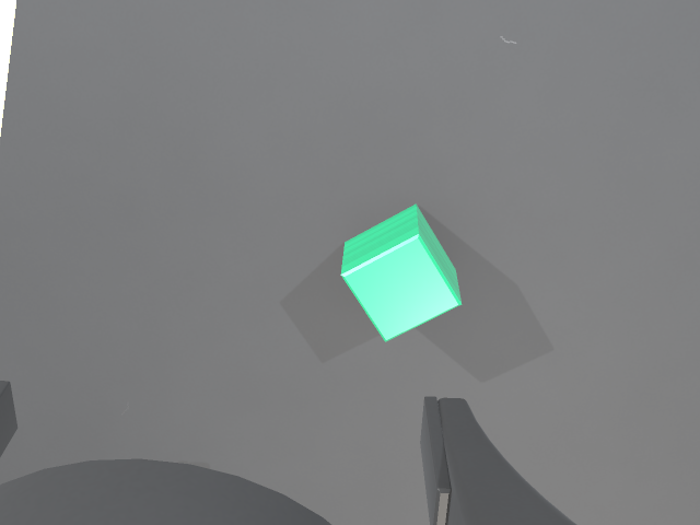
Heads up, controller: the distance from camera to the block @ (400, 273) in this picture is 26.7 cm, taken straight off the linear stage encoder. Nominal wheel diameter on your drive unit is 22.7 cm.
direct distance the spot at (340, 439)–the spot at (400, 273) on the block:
9.4 cm.
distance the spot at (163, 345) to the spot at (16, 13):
12.8 cm.
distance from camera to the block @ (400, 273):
26.7 cm.
